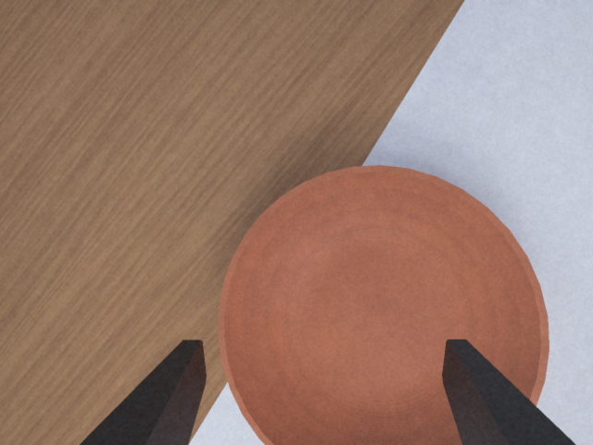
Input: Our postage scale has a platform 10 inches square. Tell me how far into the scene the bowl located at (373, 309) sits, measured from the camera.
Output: 8.2 inches.
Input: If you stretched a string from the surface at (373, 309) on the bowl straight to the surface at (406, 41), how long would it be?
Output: 5.4 inches.
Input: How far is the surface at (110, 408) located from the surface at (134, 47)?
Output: 8.3 inches.
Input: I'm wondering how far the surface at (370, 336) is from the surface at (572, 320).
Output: 3.6 inches.
